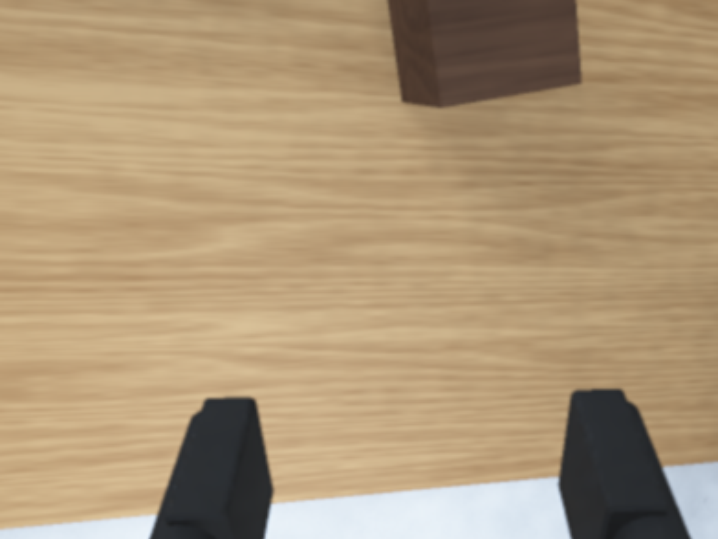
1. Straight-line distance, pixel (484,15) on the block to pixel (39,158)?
139 mm
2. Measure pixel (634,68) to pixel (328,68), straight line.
113 mm
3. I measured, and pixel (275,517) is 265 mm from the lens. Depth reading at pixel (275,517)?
265 mm
